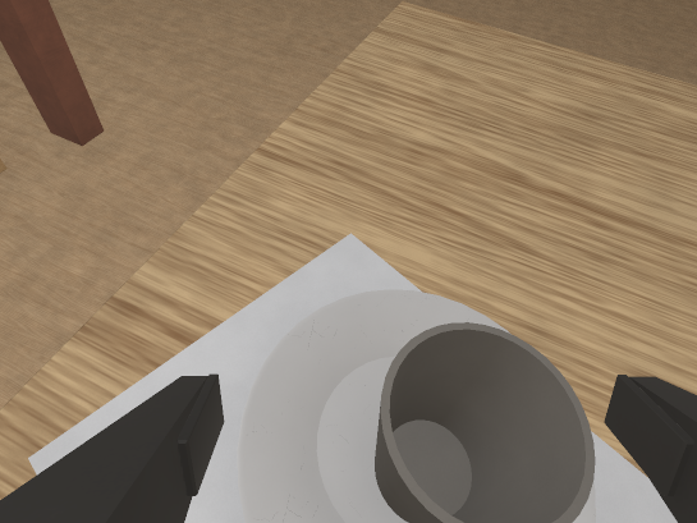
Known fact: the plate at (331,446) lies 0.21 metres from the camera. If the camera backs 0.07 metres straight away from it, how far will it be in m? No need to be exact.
0.28 metres
